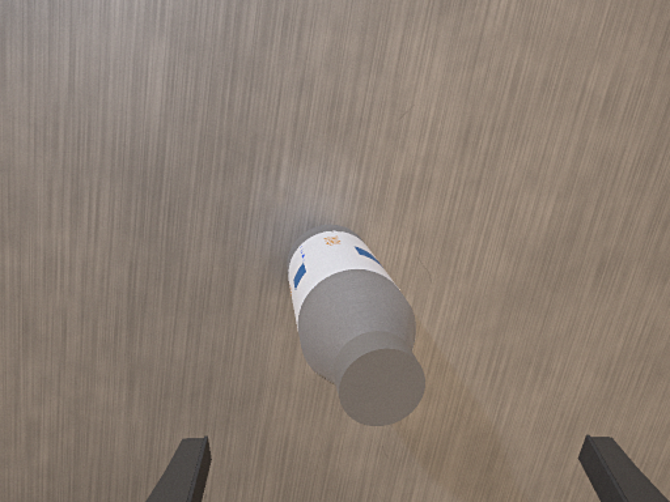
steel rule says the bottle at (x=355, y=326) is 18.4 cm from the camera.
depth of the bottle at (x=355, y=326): 18.4 cm
